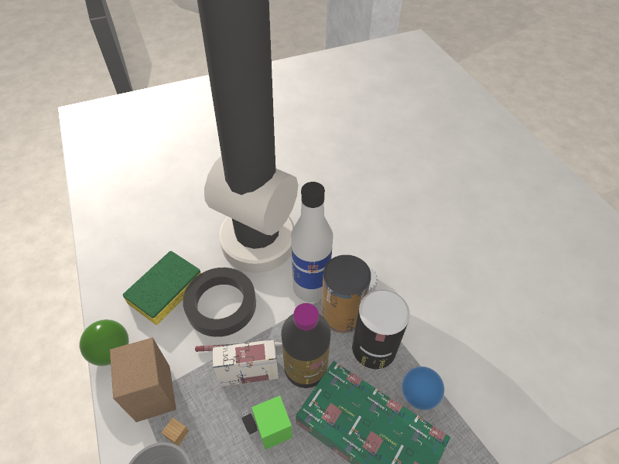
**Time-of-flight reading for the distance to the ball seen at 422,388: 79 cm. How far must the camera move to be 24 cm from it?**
55 cm

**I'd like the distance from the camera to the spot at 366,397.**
about 79.9 cm

